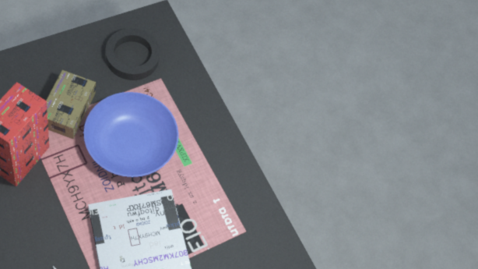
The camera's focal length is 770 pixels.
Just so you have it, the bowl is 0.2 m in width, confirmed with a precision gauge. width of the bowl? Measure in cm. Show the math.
True size = 20.0 cm (from the question)
There's nothing to calculate: the width is 20.0 cm.
